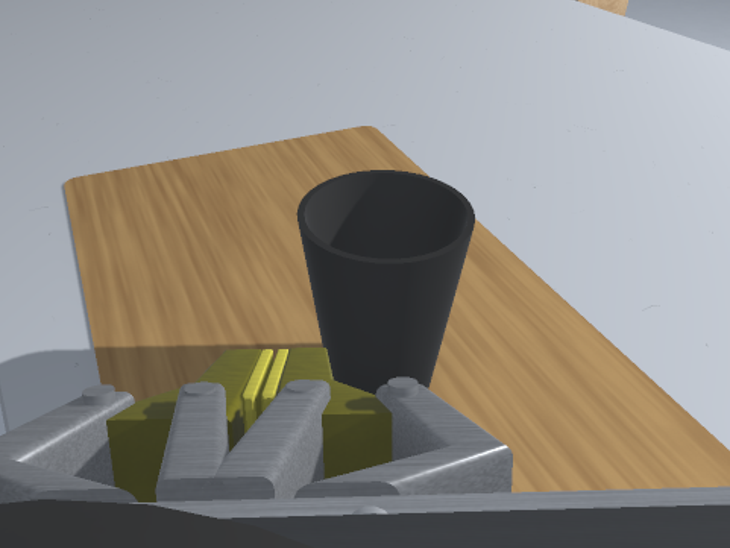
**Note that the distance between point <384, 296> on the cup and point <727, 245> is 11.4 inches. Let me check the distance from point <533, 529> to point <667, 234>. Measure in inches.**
16.3

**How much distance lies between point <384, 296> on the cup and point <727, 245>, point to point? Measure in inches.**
11.4

